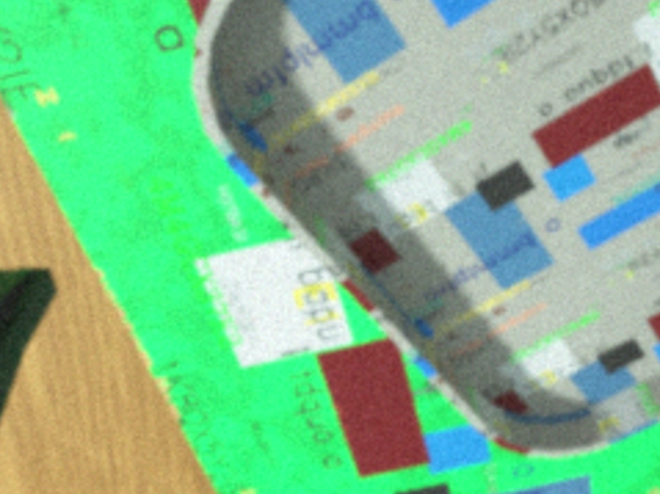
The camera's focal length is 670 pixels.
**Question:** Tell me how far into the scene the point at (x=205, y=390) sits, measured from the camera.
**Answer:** The depth is 29.4 cm.

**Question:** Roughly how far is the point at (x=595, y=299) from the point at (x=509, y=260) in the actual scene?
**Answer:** Around 4.4 cm.

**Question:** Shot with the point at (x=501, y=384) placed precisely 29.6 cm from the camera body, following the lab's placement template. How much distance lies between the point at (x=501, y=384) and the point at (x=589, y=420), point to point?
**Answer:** It comes to 4.5 cm.

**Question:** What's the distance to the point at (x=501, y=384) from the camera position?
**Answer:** It's 29.6 cm.

